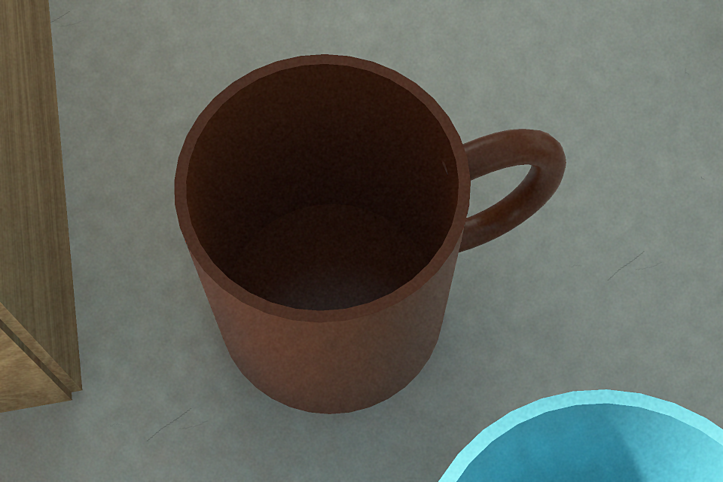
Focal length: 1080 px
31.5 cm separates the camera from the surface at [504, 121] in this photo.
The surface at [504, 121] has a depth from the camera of 31.5 cm.
